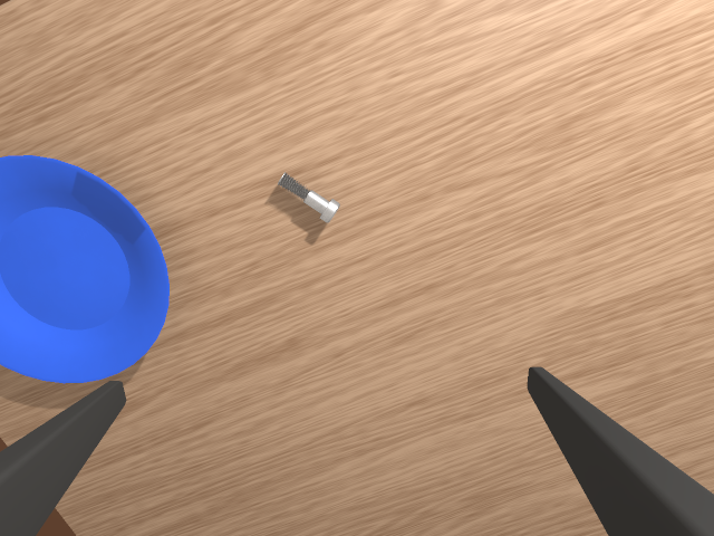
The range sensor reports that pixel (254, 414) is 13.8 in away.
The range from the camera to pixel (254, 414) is 13.8 in.
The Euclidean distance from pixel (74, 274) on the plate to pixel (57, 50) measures 5.8 in.
